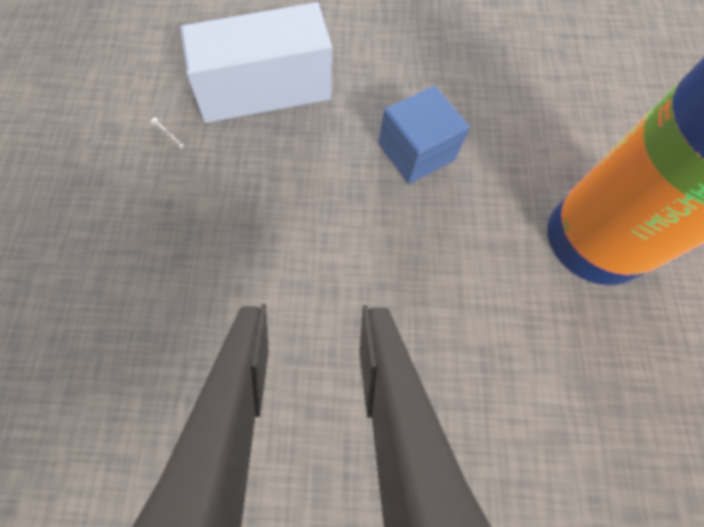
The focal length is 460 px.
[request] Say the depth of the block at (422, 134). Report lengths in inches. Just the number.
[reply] 8.3
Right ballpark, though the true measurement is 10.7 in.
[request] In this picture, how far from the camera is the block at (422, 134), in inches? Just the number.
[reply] 10.7
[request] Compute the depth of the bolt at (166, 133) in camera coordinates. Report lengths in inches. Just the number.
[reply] 11.8
